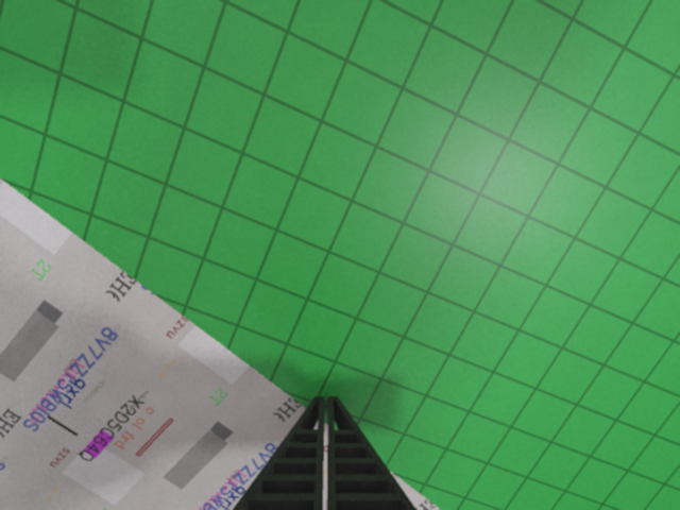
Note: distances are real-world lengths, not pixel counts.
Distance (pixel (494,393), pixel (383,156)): 3.5 inches
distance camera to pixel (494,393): 5.7 inches
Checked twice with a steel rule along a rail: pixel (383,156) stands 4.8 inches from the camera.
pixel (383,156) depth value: 4.8 inches
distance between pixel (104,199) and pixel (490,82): 4.4 inches
